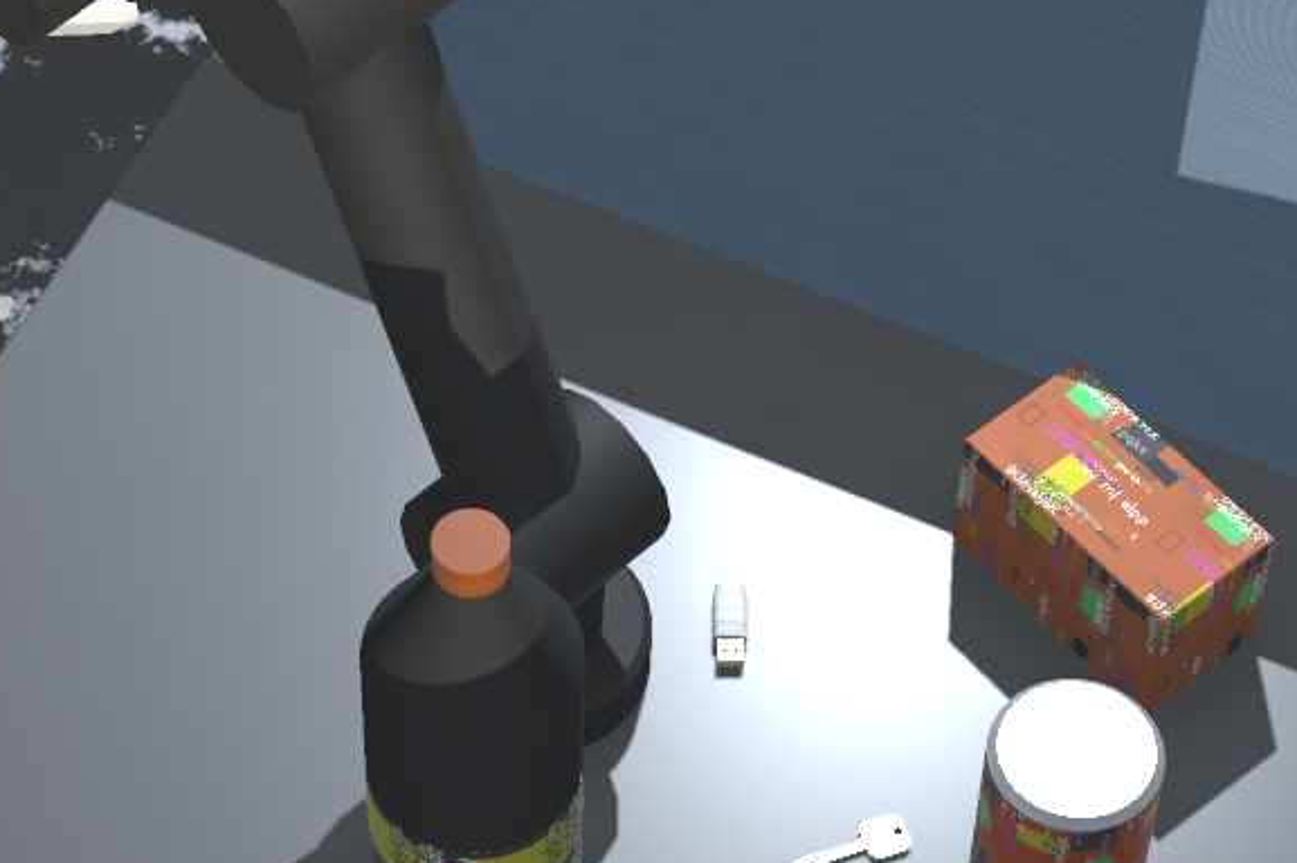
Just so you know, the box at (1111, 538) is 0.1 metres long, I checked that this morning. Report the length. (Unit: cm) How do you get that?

Real size ≈ 10.0 cm (given)
So the length is 10.0 cm.
